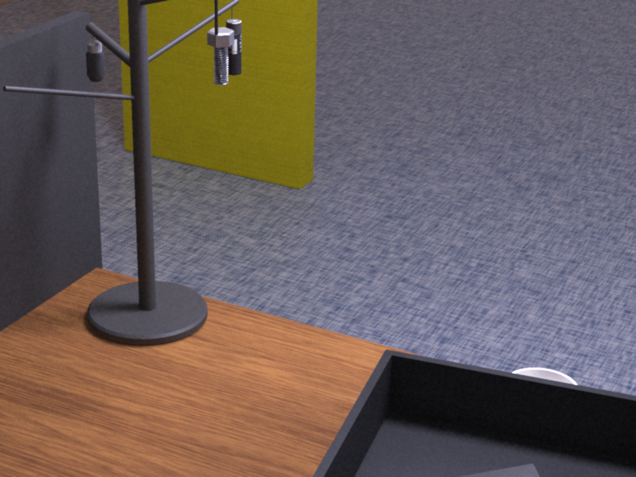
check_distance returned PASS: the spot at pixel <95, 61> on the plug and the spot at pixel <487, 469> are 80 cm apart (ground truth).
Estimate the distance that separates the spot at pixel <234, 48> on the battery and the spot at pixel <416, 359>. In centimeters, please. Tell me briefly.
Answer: Straight line: 54cm.
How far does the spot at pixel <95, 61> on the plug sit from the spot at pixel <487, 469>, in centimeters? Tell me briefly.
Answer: Straight line: 80cm.
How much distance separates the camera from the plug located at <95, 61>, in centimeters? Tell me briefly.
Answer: It's 193cm away.
